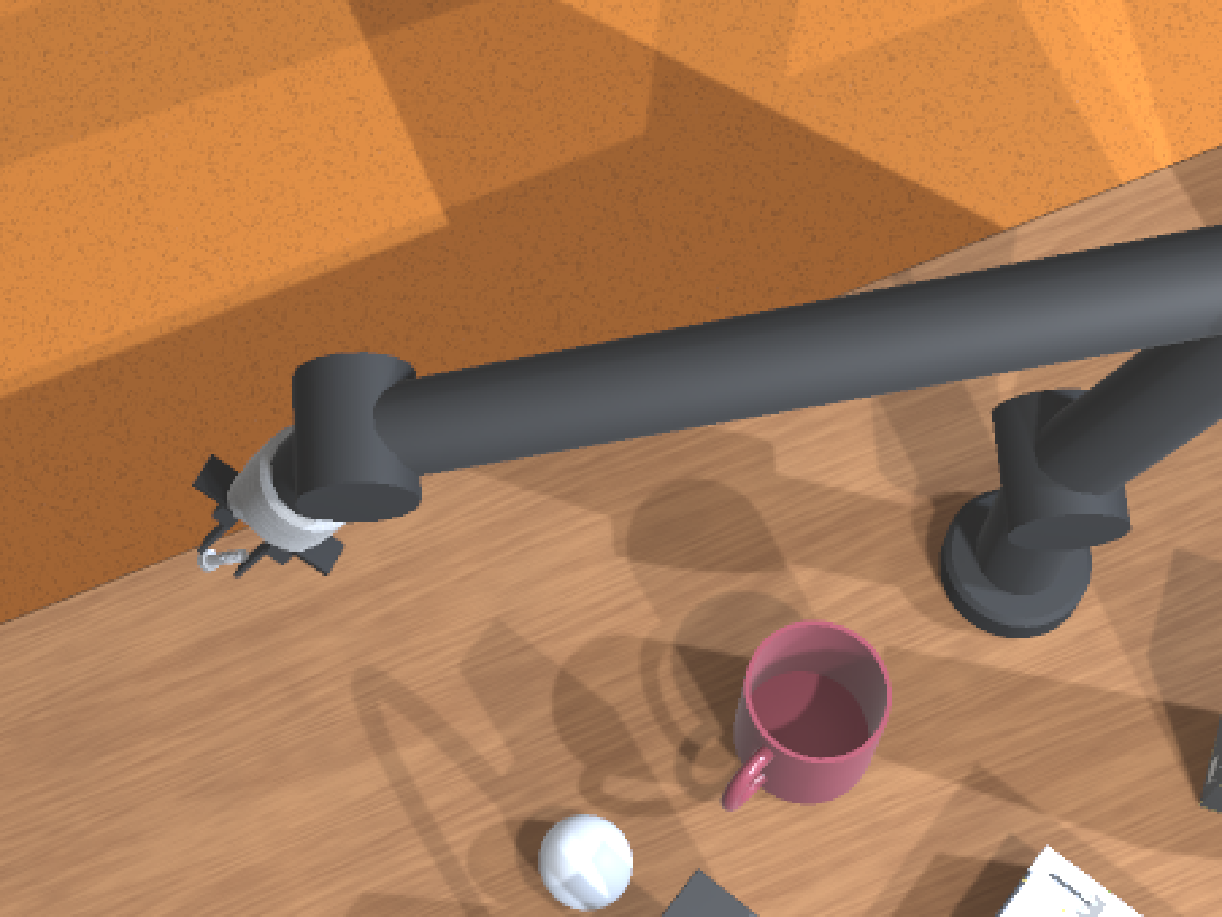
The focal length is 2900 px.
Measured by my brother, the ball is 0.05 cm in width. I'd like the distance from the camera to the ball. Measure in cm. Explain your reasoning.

0.05 cm can't be right, so I'll go by the picture.
True span ≈ 5.4 cm
Endpoints: (552, 829), (617, 894)
Span in pixels = √((617 - 552)² + (894 - 829)²) = 92 px
Depth = focal length · true span / span in pixels = 2900 · 5.4 / 92 = 170.2 cm
